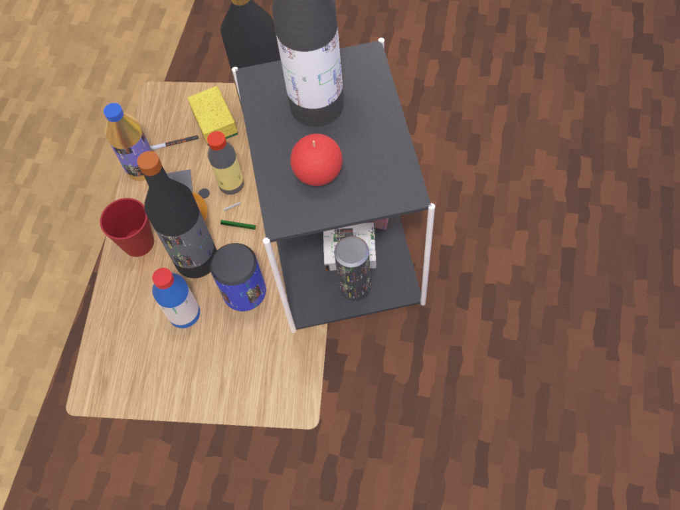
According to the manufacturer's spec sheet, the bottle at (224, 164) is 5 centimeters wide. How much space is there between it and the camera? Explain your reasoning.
Physical size = 5.0 cm (your figure)
Opposite edges: (211, 167), (236, 158)
Size in the image = √((236 - 211)² + (167 - 158)²) = 27 px
Focal length ≈ 780 px
Distance = focal length · physical size / size in the image = 780 · 5.0 / 27 = 144.4 cm
